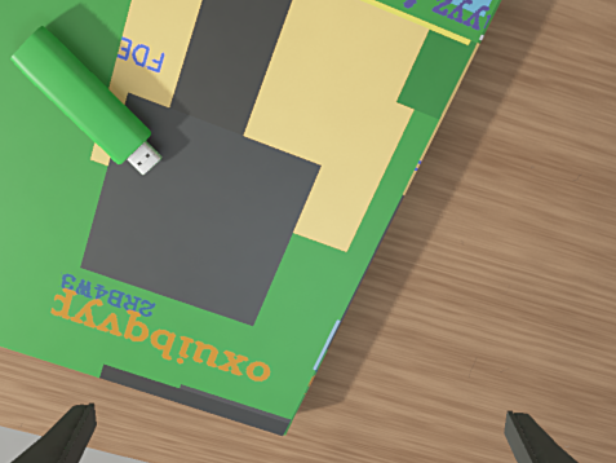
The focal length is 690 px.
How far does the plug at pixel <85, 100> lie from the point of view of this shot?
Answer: Close to 0.19 meters.
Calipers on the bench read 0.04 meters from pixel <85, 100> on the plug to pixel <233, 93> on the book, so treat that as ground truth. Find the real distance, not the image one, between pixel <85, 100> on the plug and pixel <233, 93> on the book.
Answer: No need to estimate: it's 0.04 meters.
